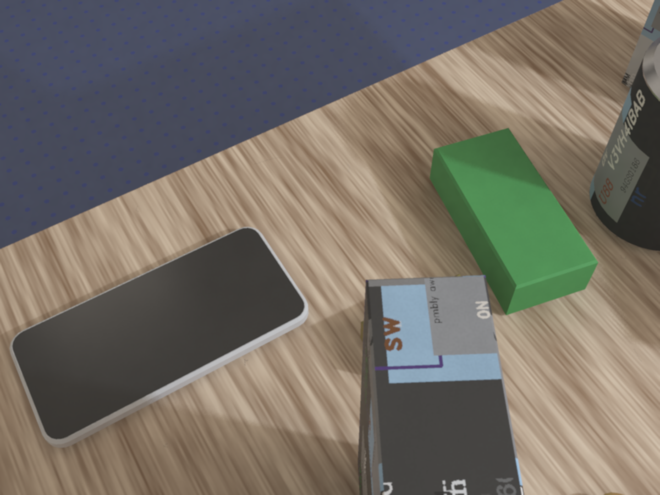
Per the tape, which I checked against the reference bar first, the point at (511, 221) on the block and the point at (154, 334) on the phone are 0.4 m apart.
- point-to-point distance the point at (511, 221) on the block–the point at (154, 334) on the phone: 0.4 m
